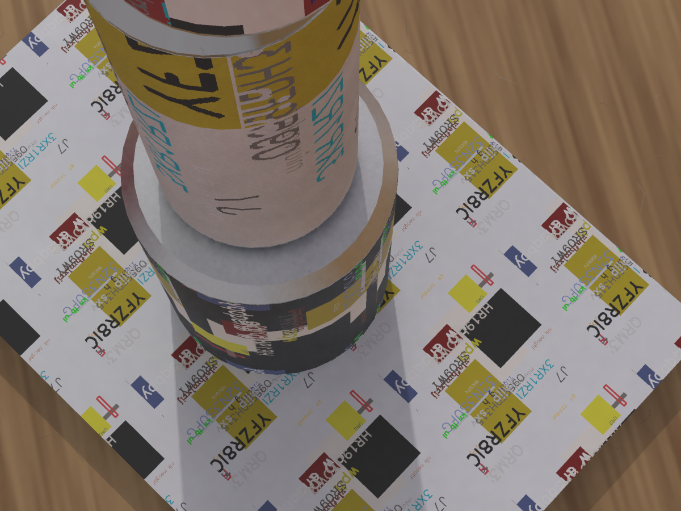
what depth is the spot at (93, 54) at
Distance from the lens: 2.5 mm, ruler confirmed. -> It looks closer to 509 mm, so I'd double-check that 2.5 mm.
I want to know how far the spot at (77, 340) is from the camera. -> The camera is 482 mm from the spot at (77, 340).
